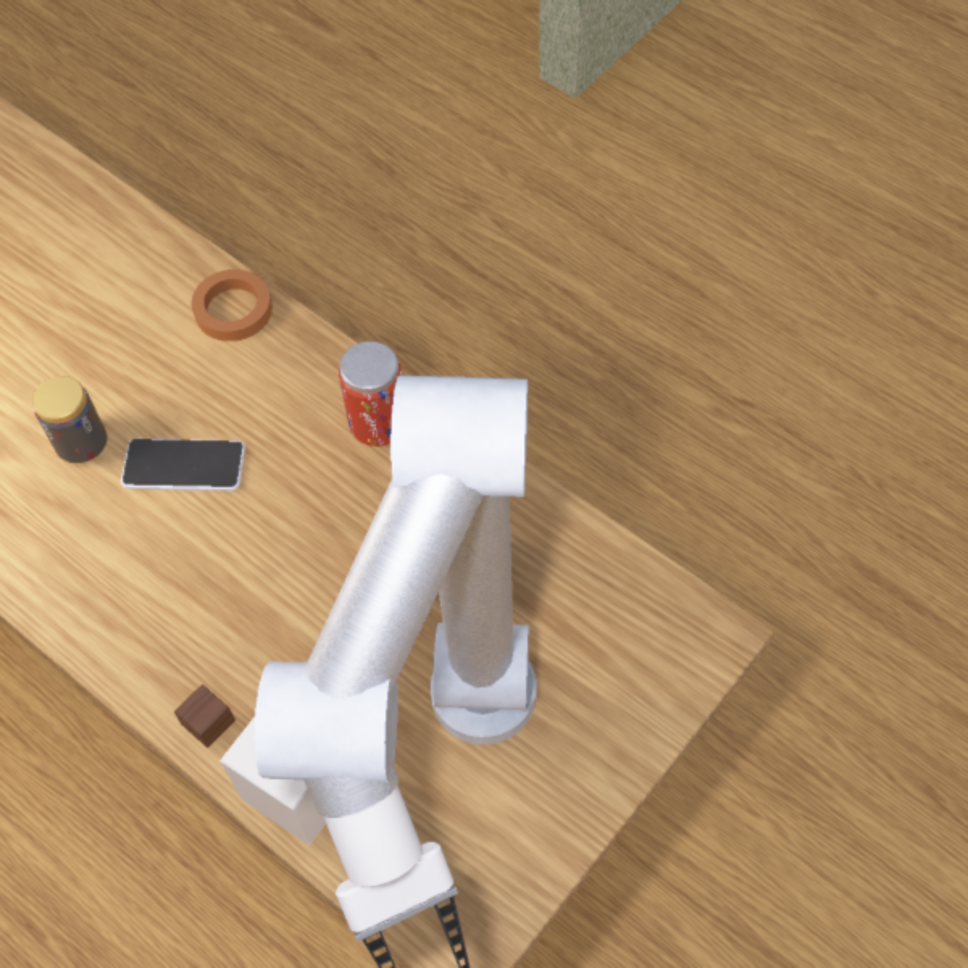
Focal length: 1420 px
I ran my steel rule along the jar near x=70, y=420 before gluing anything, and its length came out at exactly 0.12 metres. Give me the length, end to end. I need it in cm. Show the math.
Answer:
Physical size ≈ 12.0 cm (your figure)
No estimate is needed, so the answer is 12.0 cm.
